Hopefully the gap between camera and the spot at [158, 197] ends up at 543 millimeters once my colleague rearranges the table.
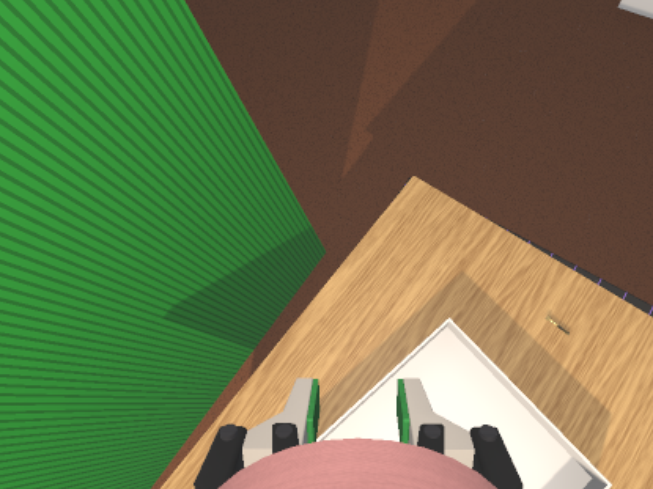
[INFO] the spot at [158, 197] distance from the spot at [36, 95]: 218 millimeters
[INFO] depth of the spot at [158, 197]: 636 millimeters
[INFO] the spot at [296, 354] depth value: 441 millimeters
